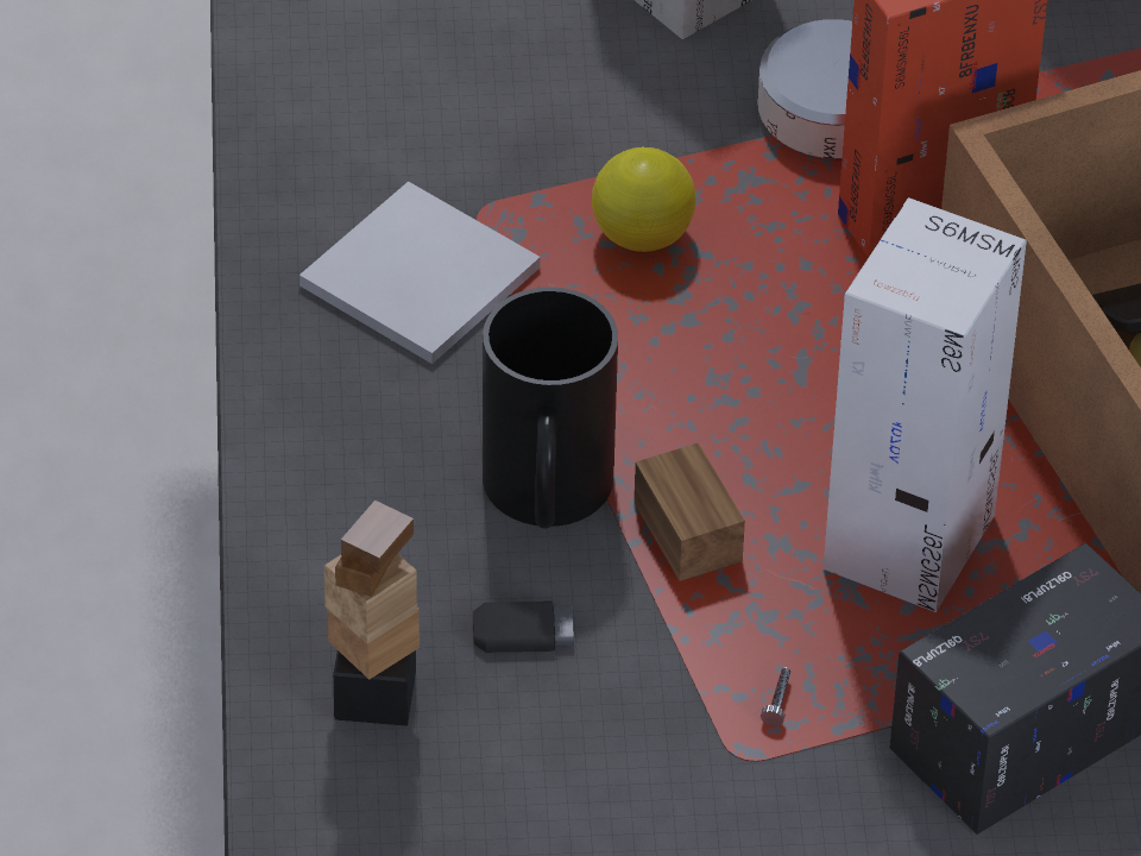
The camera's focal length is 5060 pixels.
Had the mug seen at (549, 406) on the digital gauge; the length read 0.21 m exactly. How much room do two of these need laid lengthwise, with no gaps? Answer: 0.42 m
